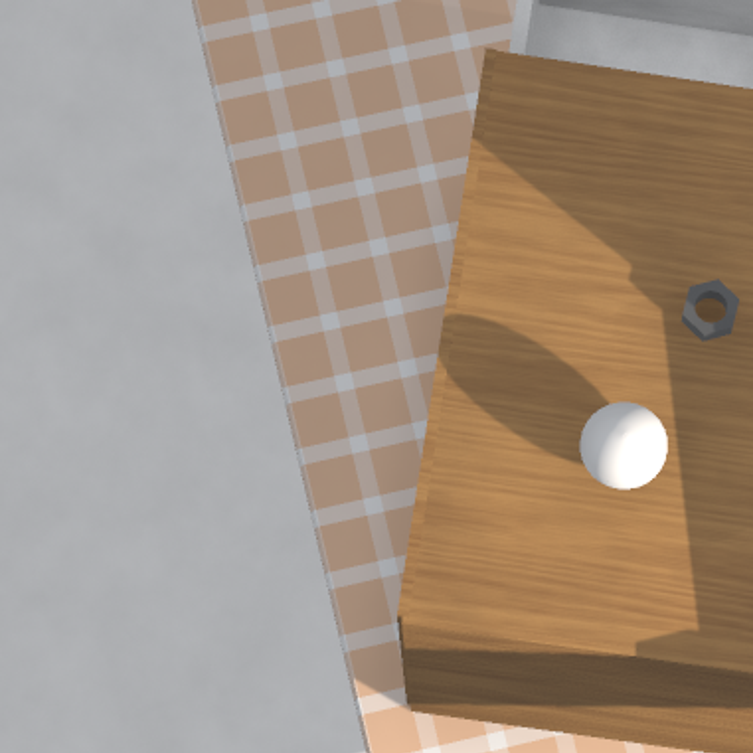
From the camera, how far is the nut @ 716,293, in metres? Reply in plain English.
Looks like 2.1 meters.
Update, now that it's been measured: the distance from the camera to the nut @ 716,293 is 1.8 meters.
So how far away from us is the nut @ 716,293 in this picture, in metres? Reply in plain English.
It's 1.8 meters away.
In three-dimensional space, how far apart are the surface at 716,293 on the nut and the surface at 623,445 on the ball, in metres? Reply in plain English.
0.1 meters
